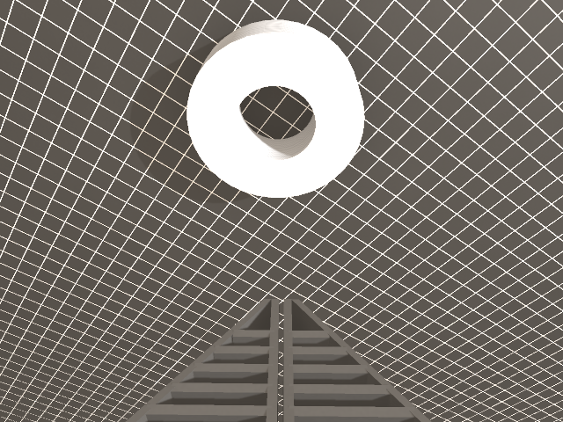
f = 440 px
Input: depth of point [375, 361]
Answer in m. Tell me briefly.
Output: That's 0.294 m.
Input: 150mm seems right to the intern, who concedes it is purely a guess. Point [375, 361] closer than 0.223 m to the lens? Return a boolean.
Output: False
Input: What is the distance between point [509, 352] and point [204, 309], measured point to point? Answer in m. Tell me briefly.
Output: That's roughly 0.199 m.
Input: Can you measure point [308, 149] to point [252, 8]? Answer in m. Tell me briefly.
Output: My estimate is 0.057 m.
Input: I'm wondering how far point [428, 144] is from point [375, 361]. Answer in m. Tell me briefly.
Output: Around 0.164 m, point to point.
